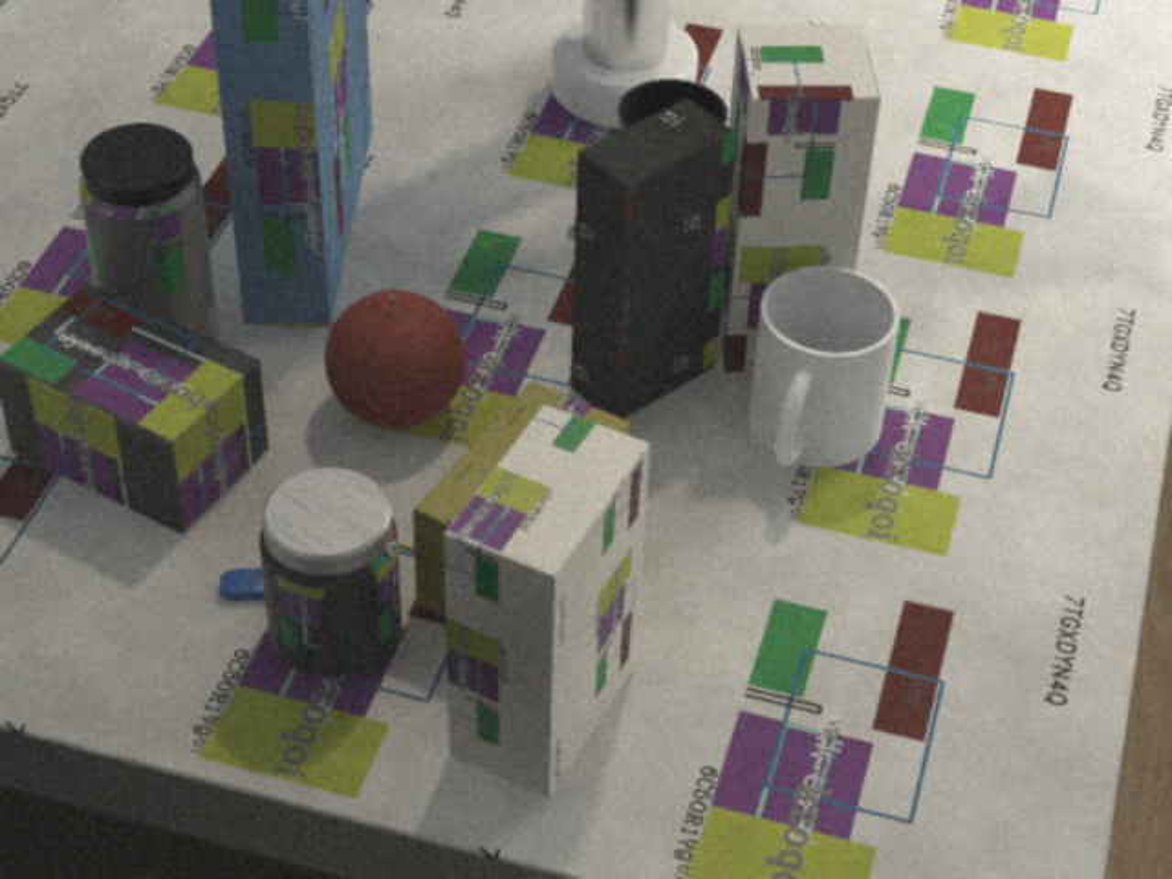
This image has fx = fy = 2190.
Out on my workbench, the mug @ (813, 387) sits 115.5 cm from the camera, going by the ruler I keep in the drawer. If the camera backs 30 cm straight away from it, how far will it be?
145.5 cm
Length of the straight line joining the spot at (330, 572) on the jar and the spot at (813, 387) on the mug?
approx. 28.7 cm
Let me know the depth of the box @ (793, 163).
approx. 114.6 cm
